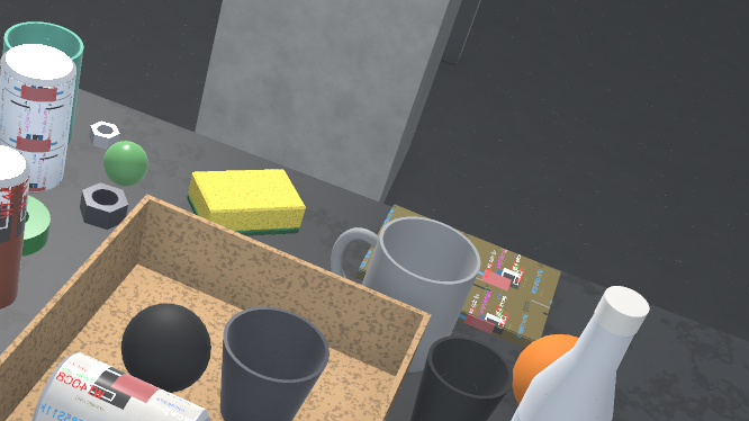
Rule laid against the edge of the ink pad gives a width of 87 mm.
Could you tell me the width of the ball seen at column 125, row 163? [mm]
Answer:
41
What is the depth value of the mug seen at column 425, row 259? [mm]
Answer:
1039
